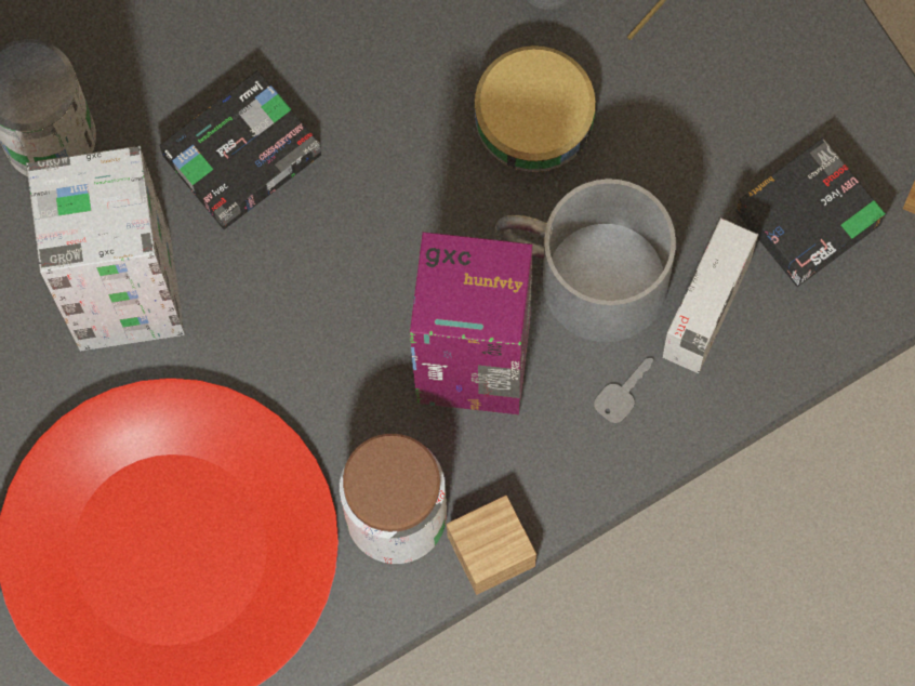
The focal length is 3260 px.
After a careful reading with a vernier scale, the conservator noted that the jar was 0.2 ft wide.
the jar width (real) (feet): 0.2
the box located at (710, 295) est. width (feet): 0.1
